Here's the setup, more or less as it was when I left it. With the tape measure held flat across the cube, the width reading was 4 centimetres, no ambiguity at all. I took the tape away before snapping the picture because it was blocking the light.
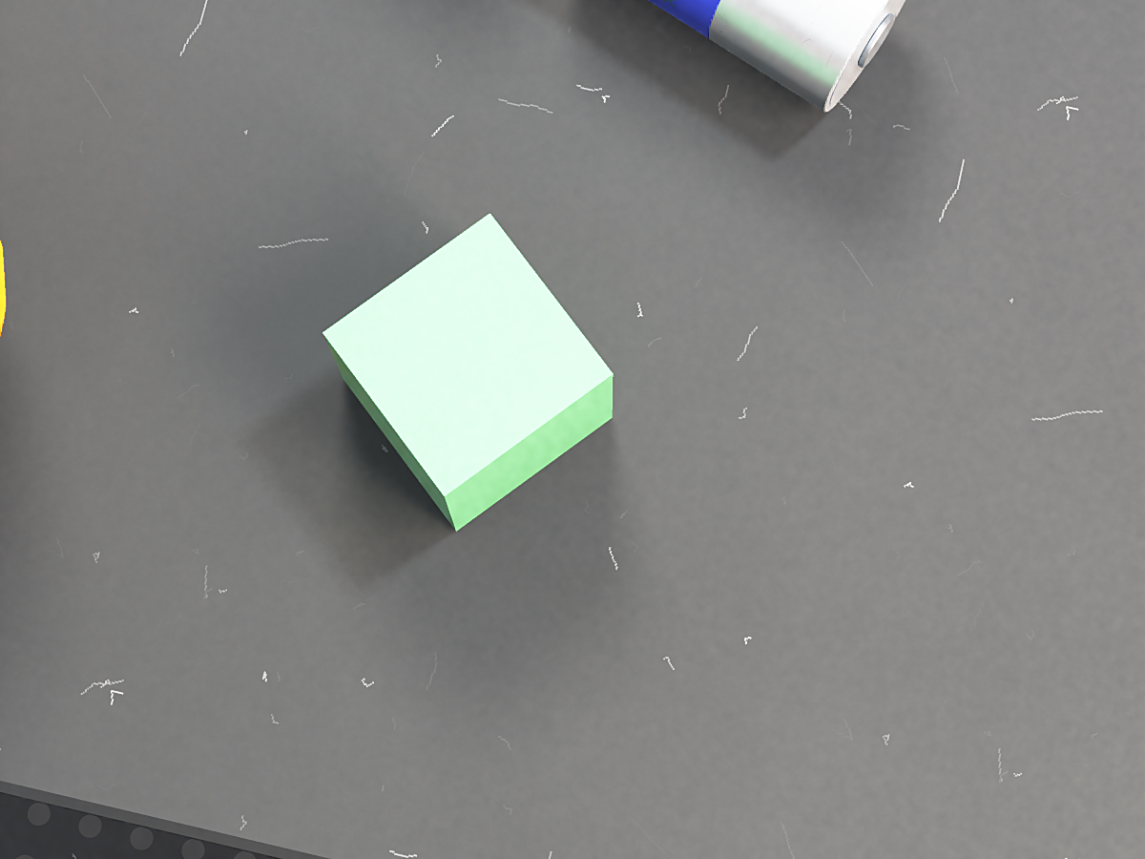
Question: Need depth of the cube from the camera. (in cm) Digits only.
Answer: 45.4

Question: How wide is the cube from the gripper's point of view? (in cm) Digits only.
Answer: 4

